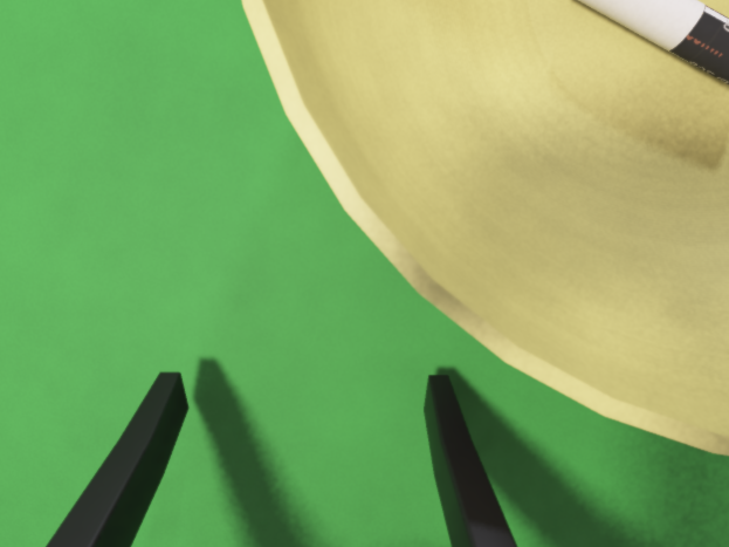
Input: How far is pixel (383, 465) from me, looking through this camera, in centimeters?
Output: In camera coordinates, pixel (383, 465) has a depth of 13.3 cm.
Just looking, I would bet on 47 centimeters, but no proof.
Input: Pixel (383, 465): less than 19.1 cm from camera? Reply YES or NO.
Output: YES
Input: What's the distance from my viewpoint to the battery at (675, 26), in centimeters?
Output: The depth at the battery at (675, 26) is 10.5 cm.
